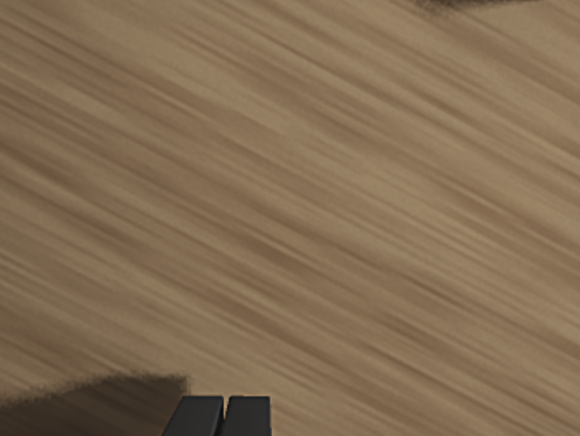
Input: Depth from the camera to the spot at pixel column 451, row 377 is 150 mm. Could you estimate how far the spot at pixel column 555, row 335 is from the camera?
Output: 149 mm
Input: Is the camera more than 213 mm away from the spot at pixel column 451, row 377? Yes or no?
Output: no
